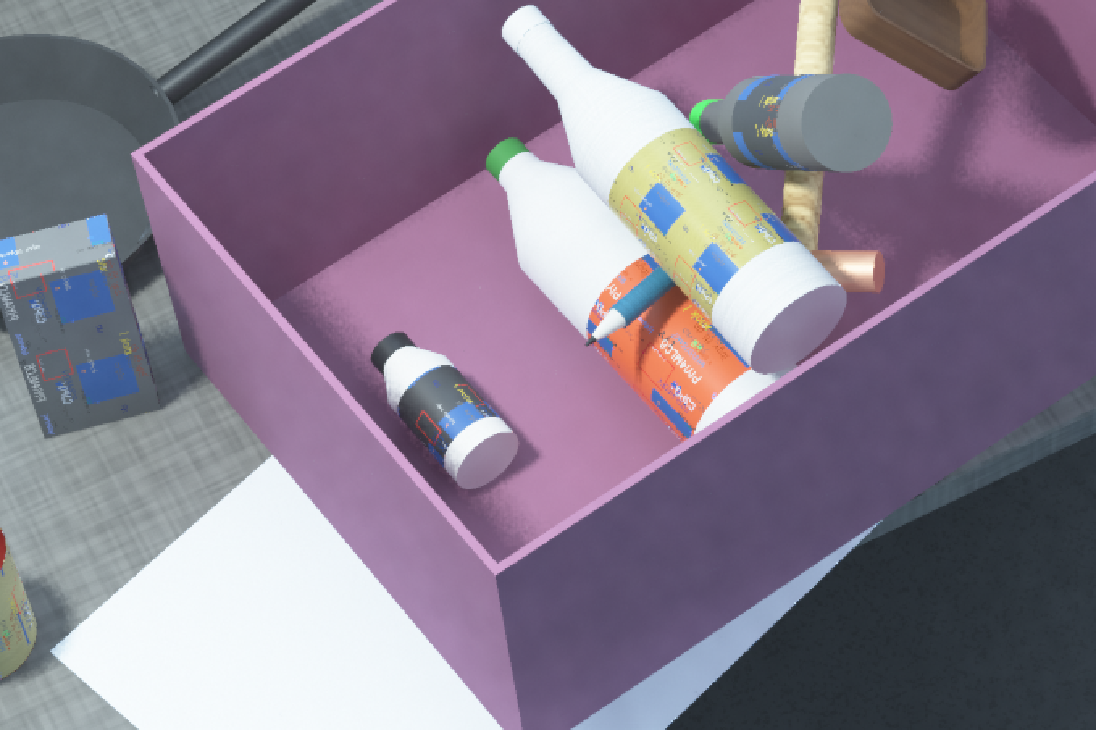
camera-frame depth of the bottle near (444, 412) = 250cm.
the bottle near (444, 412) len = 12cm.
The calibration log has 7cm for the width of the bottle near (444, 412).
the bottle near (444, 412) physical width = 7cm.
